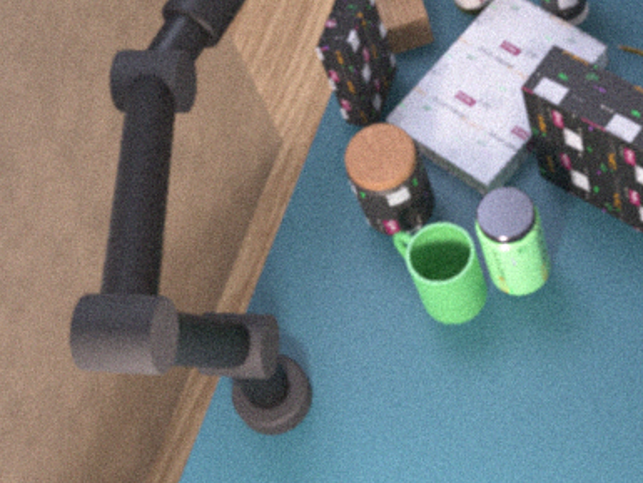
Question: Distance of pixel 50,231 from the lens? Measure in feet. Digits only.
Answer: 6.7

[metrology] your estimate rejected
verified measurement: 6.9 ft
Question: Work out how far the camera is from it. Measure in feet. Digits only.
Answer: 6.9

